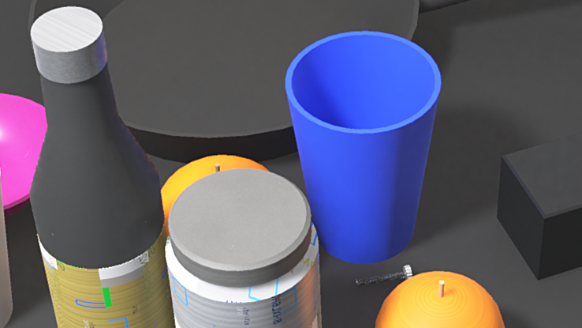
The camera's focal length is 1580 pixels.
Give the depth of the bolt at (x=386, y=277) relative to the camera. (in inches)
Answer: roughly 33.8 in
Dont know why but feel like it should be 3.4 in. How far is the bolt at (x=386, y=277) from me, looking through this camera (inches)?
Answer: roughly 33.8 in
